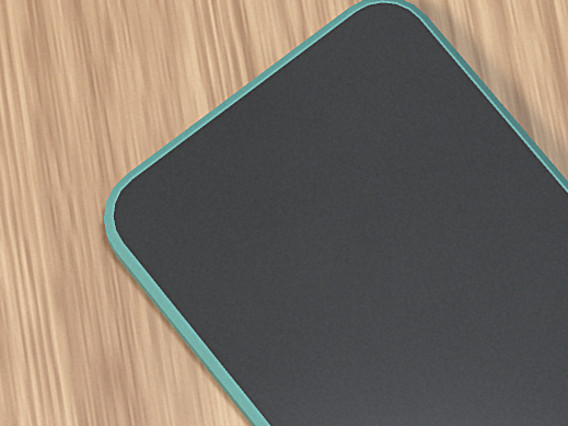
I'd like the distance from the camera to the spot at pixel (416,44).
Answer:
About 55.6cm
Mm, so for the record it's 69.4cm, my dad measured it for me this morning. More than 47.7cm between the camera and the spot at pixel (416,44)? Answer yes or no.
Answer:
Yes
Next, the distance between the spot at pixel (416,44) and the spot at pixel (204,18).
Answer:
About 5.5cm
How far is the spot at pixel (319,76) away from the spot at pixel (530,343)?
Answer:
About 8.4cm
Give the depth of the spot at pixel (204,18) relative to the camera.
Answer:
About 70.7cm
